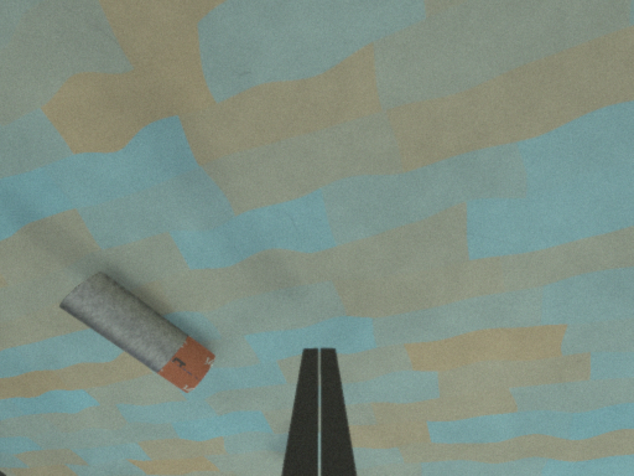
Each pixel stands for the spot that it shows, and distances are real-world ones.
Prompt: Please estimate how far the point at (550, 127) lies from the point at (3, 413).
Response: about 37.3 cm

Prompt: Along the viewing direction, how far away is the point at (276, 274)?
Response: about 12.5 cm

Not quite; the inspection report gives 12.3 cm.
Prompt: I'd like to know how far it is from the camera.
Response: 12.3 cm

